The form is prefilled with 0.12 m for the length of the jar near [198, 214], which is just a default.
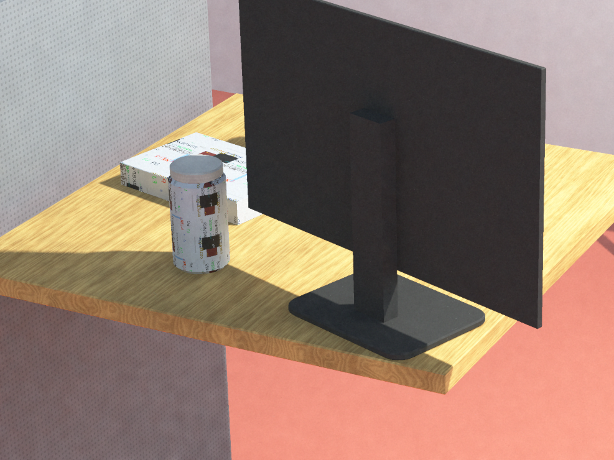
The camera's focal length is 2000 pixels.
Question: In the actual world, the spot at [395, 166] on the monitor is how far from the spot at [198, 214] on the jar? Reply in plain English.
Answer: Close to 0.33 m.

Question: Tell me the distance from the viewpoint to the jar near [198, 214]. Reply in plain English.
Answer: About 2.66 m from the camera.

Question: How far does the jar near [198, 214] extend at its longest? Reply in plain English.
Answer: 0.16 m, roughly.

